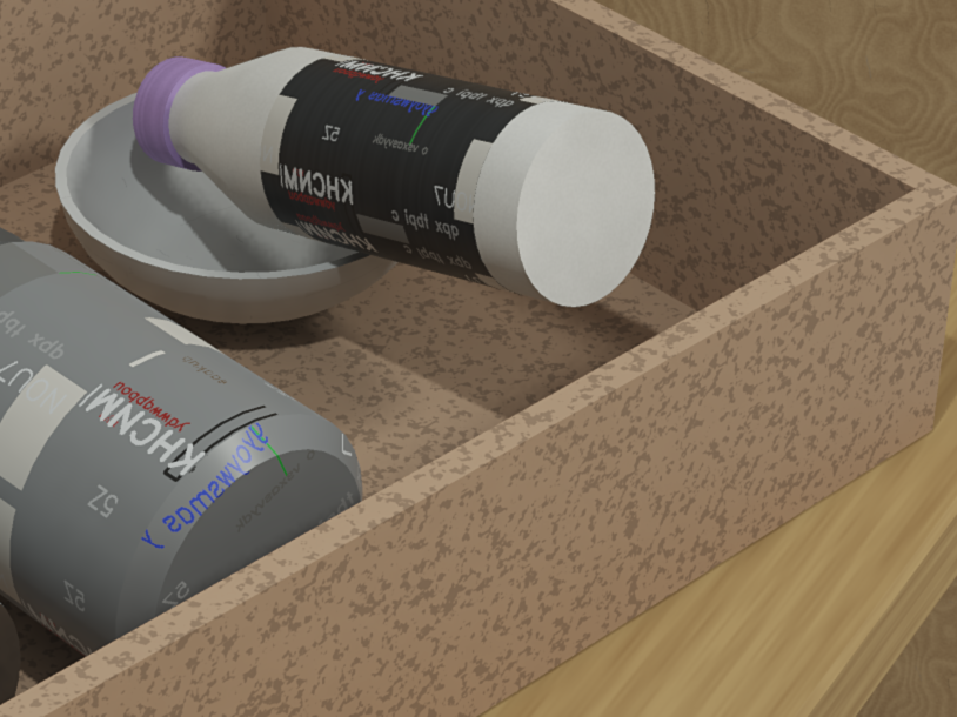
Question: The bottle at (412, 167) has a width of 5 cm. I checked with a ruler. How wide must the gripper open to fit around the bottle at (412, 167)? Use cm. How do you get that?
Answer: Actual size ≈ 5.0 cm (as stated)
So the width is 5.0 cm.
